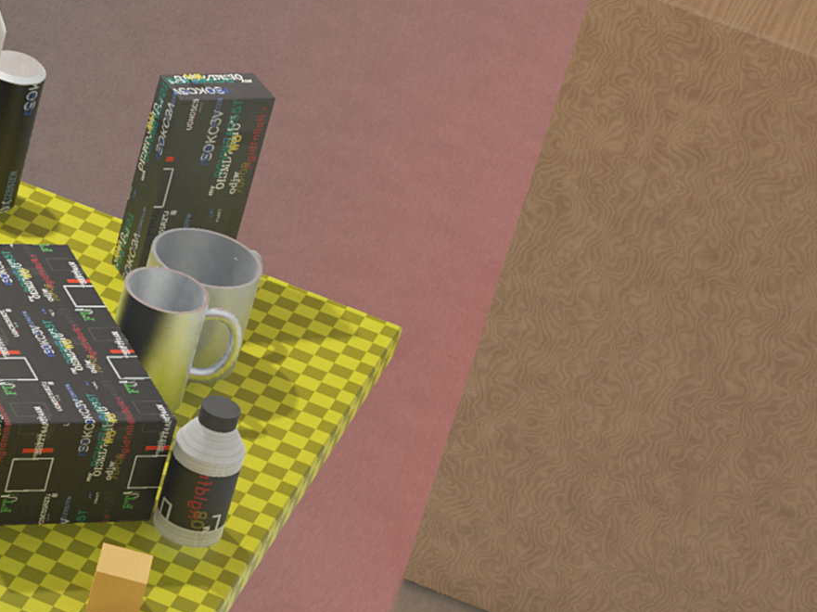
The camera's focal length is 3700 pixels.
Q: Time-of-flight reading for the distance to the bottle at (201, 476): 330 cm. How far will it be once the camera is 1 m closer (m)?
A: 2.3 m
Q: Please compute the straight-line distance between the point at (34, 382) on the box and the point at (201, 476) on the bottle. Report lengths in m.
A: approx. 0.17 m
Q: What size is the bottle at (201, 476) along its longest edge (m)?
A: approx. 0.14 m
